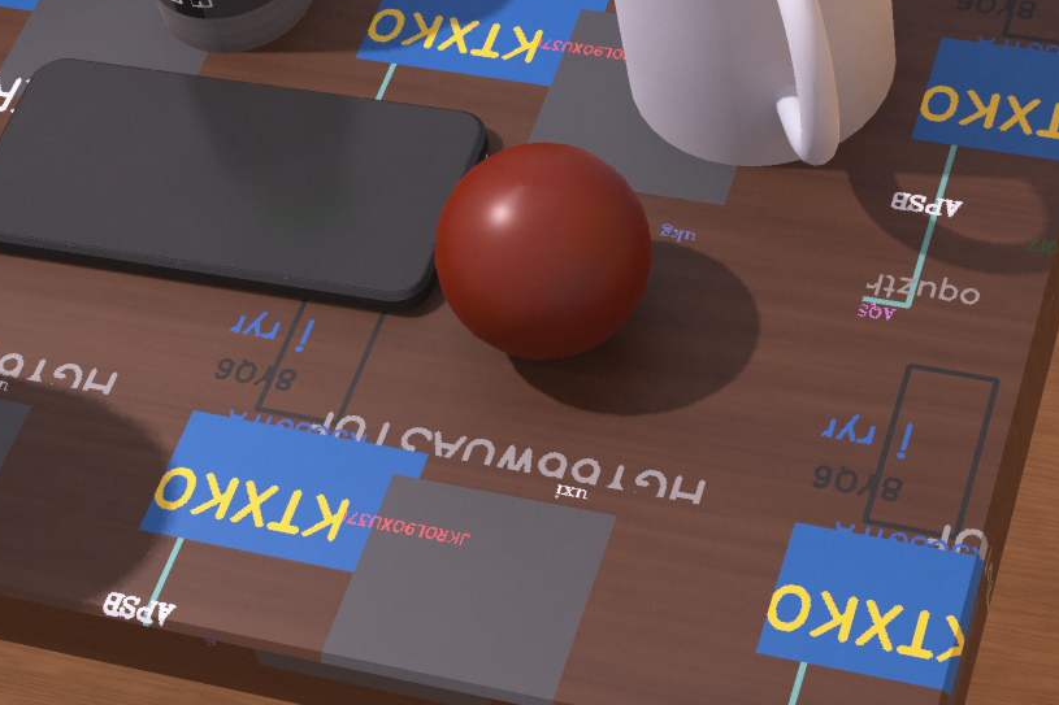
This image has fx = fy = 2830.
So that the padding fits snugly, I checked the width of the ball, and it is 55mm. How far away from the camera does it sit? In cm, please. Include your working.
Physical size = 5.5 cm (your figure)
Edge pixels: (435, 251), (651, 251)
Size in the image = 651 - 435 = 216 px
Depth = focal length * physical size / size in the image = 2830 * 5.5 / 216 = 72.1 cm
